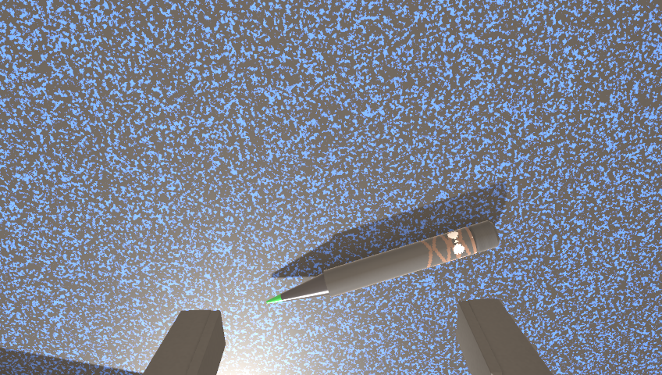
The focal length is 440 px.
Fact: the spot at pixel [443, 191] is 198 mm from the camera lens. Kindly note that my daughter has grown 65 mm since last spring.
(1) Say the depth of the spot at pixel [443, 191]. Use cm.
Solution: That's given as 19.8 cm.
